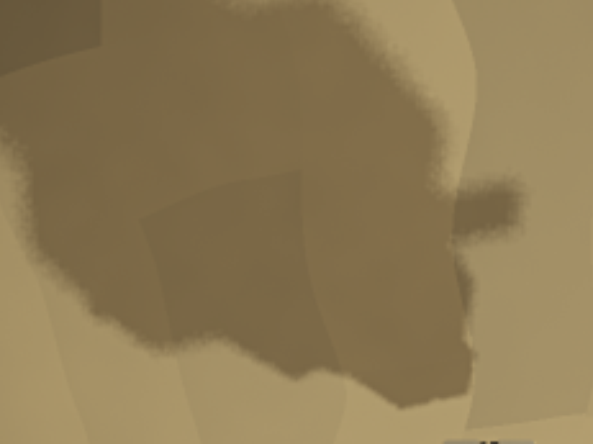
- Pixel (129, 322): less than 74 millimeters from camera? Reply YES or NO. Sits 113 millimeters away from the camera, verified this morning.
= NO
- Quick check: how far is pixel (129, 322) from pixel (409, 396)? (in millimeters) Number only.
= 60
